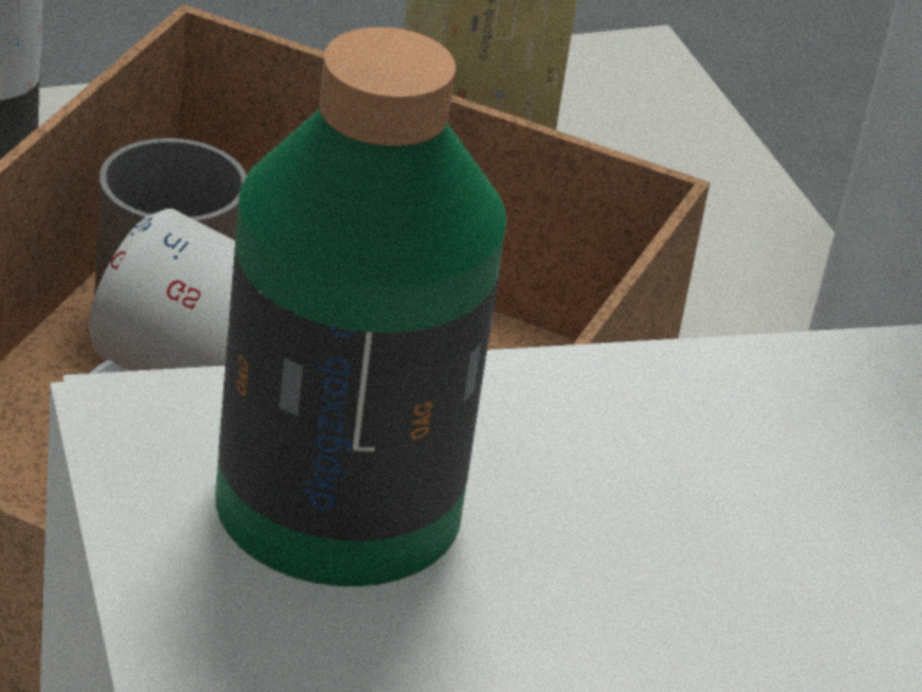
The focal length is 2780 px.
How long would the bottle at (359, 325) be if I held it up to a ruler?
139 millimetres
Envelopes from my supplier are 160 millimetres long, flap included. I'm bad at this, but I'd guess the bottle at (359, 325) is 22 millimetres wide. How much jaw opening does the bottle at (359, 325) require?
62 millimetres
